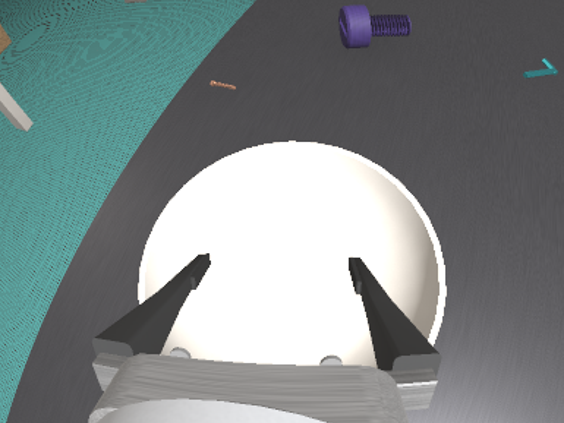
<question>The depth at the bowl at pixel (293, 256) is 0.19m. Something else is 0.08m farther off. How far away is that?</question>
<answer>0.27m</answer>
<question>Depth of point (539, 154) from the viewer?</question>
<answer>0.212m</answer>
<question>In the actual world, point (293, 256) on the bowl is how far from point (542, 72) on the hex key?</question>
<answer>0.288m</answer>
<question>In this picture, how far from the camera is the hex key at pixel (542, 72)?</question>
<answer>0.246m</answer>
